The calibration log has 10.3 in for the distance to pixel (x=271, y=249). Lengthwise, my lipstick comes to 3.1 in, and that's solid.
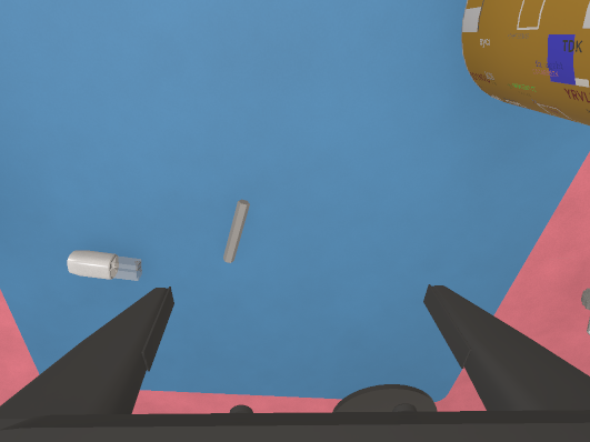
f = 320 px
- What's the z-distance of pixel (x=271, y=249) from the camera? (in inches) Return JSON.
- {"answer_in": 10.3}
